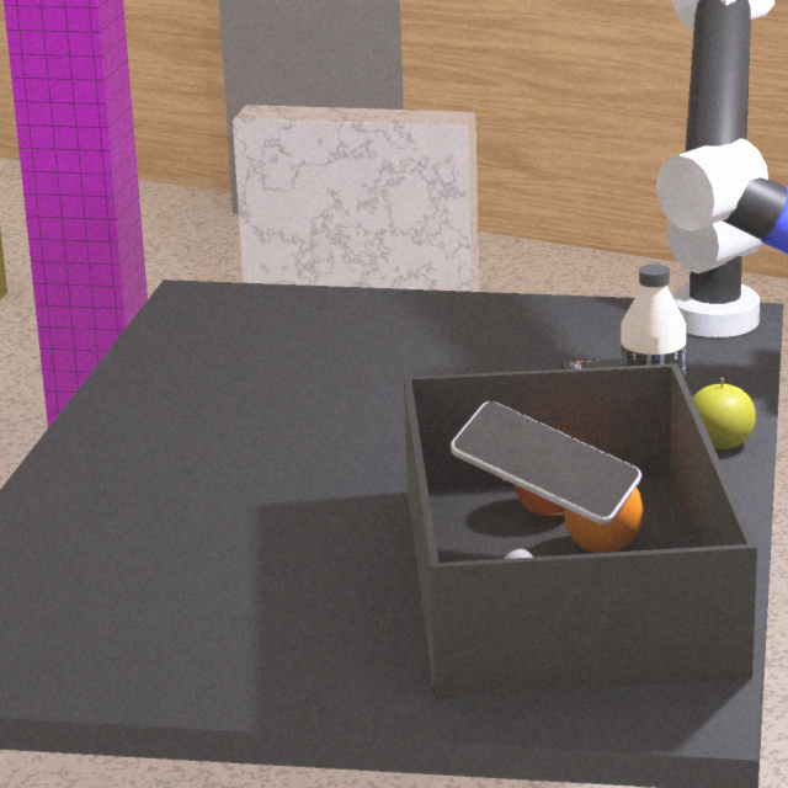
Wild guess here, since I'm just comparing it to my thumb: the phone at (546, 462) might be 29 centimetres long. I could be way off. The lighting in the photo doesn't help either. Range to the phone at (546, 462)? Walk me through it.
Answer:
Actual span ≈ 16.0 cm
Endpoints: (467, 424), (626, 499)
Span in pixels = √((626 − 467)² + (499 − 424)²) = 176 px
Focal length ≈ 2220 px
Depth = focal length × actual span / span in pixels = 2220 × 16.0 / 176 = 201.8 cm
